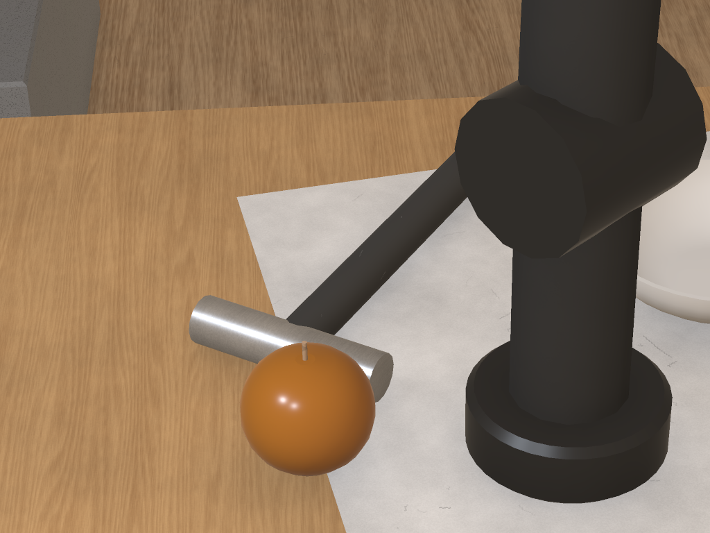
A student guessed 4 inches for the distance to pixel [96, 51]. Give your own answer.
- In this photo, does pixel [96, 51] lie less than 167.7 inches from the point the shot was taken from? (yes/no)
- yes
